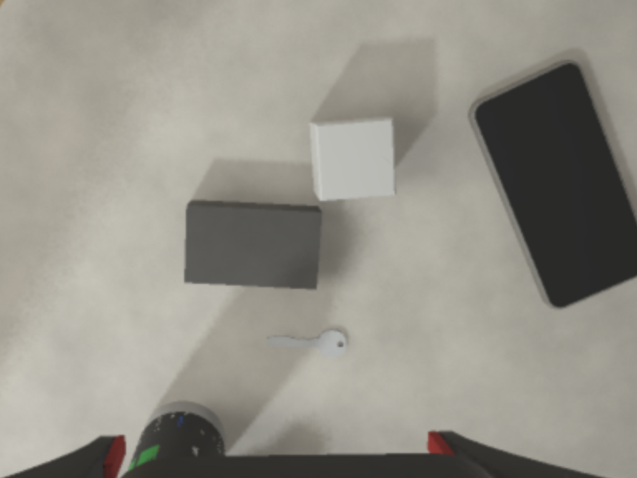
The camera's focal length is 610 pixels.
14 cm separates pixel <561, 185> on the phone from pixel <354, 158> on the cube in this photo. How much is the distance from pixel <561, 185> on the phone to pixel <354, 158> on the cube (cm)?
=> 14
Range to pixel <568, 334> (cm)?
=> 43.1
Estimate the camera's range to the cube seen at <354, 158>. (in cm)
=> 35
